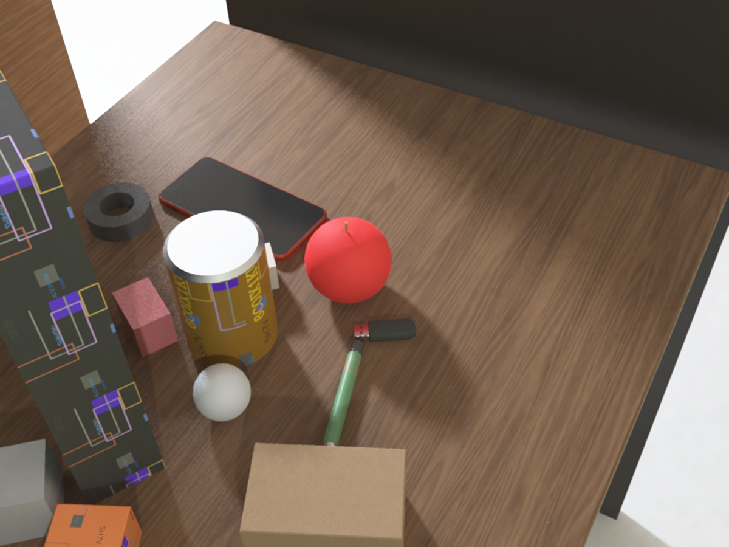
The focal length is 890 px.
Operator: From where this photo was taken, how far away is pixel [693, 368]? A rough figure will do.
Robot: 162 centimetres
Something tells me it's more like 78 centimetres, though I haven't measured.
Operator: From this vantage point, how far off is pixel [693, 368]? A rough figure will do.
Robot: 162 centimetres
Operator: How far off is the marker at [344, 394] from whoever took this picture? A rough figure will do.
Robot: 68 centimetres
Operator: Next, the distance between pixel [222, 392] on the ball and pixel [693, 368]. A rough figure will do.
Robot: 120 centimetres
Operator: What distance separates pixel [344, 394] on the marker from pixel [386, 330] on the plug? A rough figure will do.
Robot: 7 centimetres
